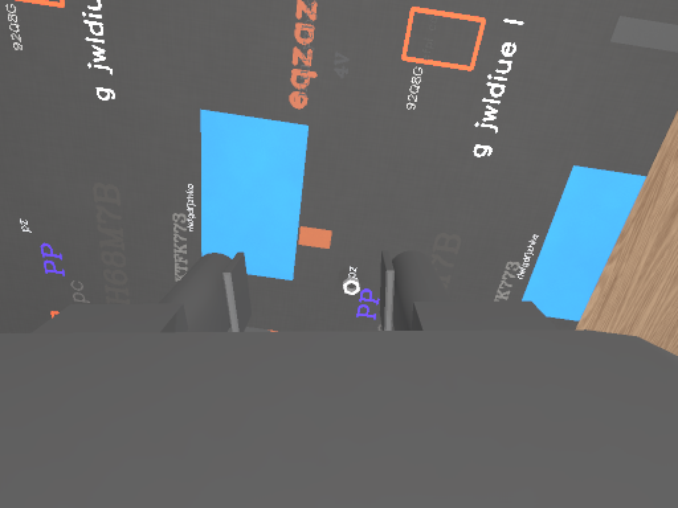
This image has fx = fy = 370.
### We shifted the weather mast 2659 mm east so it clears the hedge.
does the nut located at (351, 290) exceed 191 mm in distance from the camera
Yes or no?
Yes.

